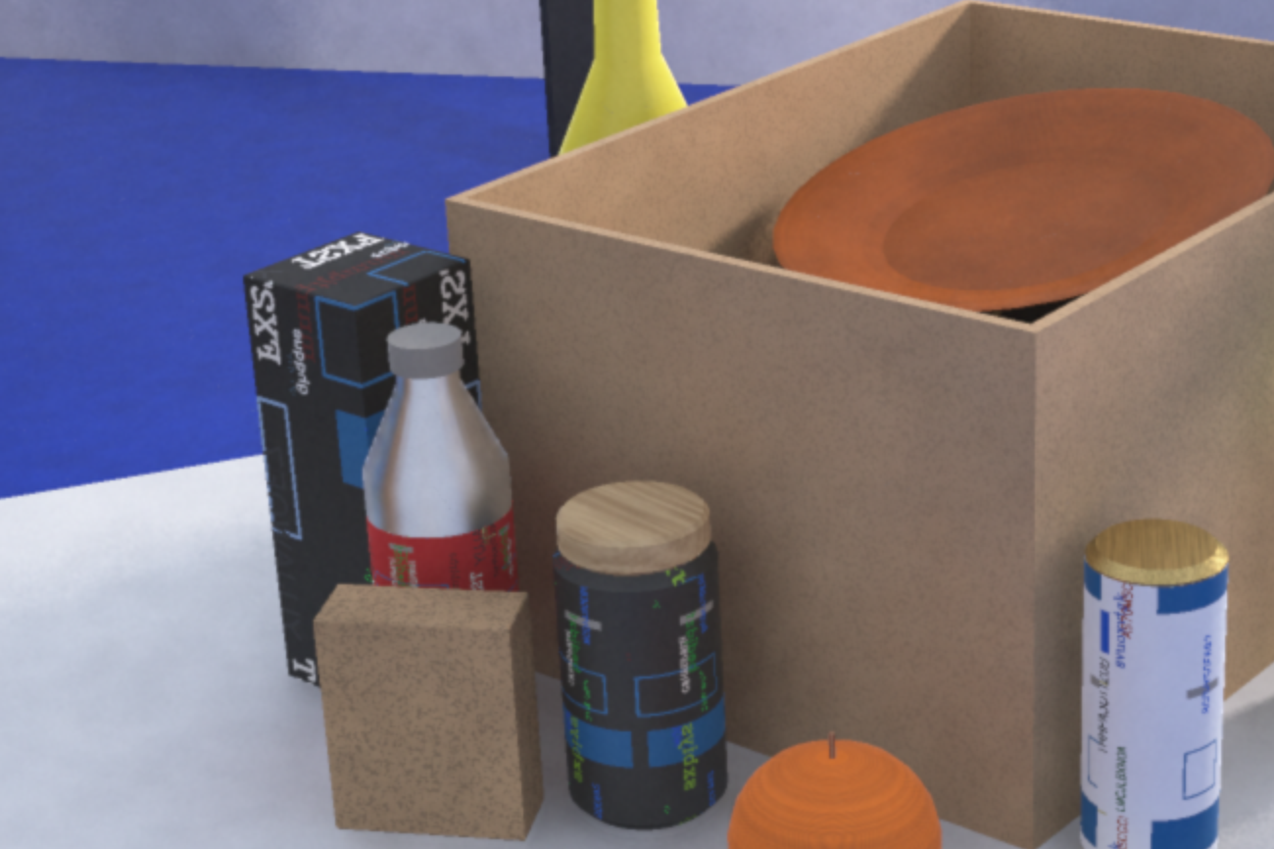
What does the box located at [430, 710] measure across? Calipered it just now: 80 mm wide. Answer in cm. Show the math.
Physical size = 8.0 cm (from the question)
No estimate is needed, so the answer is 8.0 cm.
